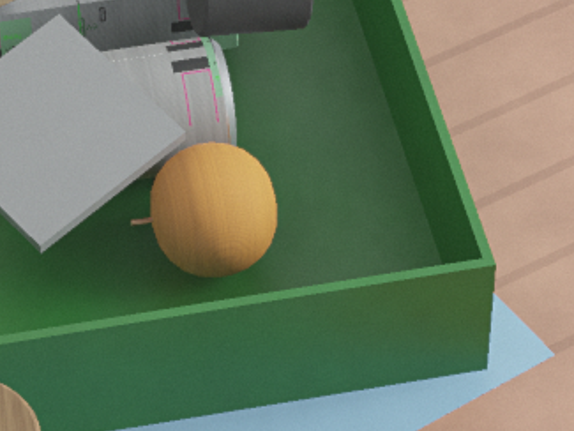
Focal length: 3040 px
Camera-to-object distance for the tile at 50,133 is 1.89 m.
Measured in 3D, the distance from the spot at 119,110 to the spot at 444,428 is 0.28 m.
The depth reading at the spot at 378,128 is 2.02 m.
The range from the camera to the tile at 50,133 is 1.89 m.
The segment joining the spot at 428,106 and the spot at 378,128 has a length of 0.12 m.
